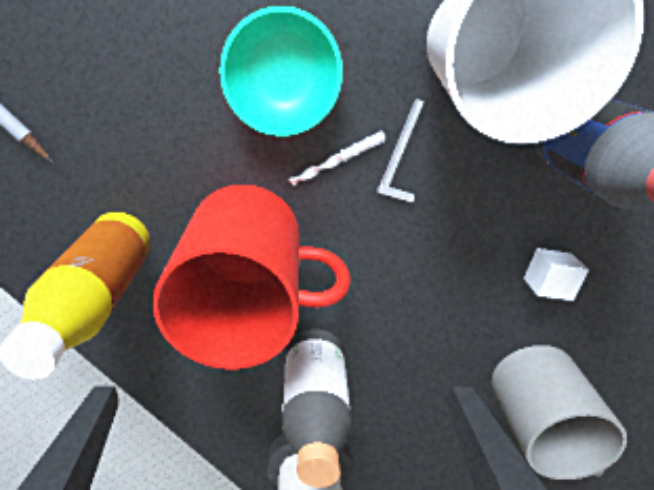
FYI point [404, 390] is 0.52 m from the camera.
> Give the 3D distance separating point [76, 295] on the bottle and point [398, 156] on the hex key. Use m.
I get 0.27 m.
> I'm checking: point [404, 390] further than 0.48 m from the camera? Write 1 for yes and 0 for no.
1
